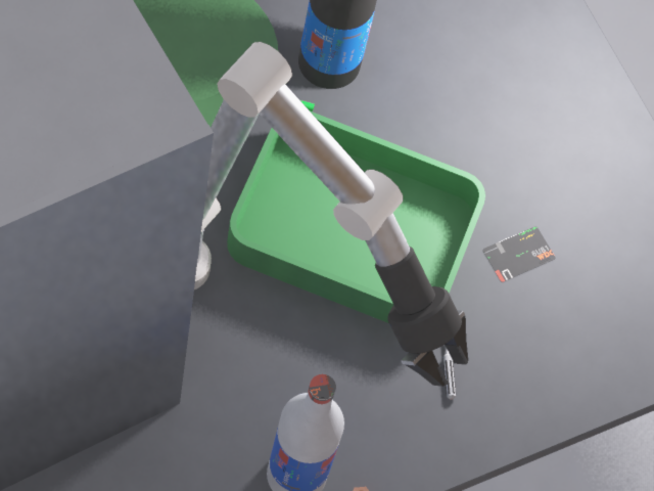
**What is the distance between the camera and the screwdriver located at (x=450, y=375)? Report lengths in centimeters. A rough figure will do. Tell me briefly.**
About 257 cm from the camera.

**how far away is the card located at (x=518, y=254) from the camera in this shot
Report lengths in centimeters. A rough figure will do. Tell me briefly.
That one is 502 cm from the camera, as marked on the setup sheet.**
Using the given value, 502 cm.

